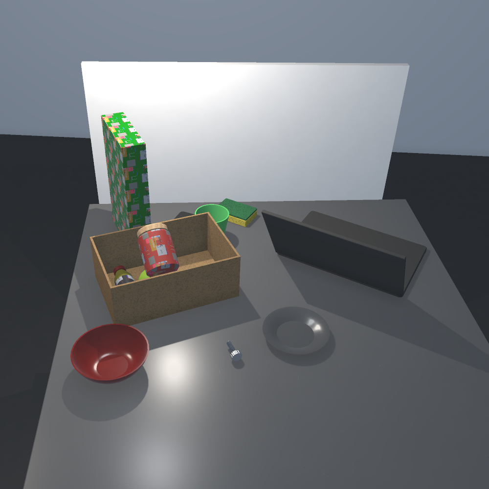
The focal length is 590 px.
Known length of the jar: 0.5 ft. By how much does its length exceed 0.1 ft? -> That would be 0.4 ft.
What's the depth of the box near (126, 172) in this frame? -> The depth is 5.9 ft.
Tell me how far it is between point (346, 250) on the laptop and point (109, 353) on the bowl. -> It comes to 2.4 ft.
